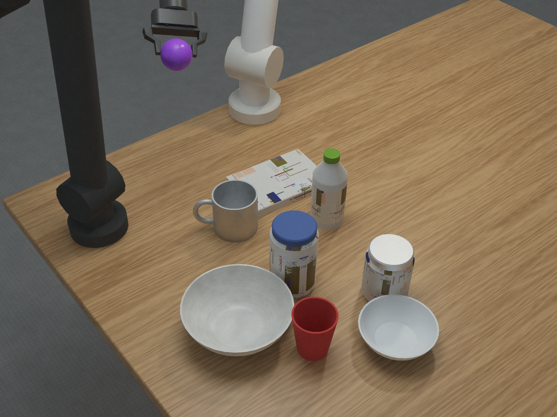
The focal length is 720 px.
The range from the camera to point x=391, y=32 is 128.3 inches.
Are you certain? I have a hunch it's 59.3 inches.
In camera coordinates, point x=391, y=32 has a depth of 128.3 inches.
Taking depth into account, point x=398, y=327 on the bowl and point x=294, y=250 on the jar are 8.6 inches apart.
